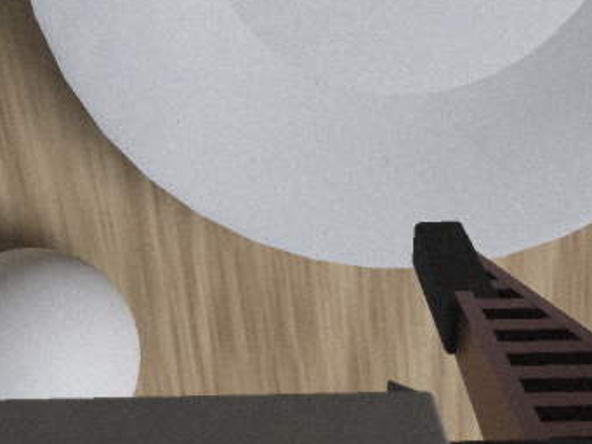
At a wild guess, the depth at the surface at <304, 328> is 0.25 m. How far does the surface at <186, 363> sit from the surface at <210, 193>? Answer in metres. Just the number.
0.068
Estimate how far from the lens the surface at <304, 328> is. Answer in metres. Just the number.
0.275
